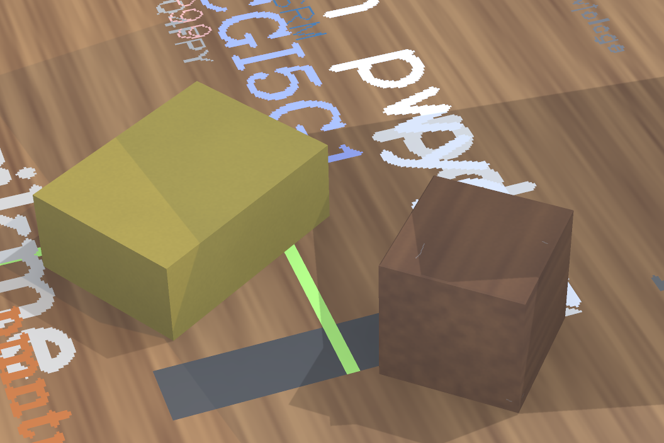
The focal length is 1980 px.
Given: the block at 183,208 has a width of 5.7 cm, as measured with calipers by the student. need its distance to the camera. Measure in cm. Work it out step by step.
Physical size: about 5.7 cm (given)
Edge pixels: (80, 286), (283, 123)
Size in the image = sqrt((283 - 80)^2 + (286 - 123)^2) = 260 px
Depth = focal length * physical size / size in the image = 1980 * 5.7 / 260 = 43.4 cm
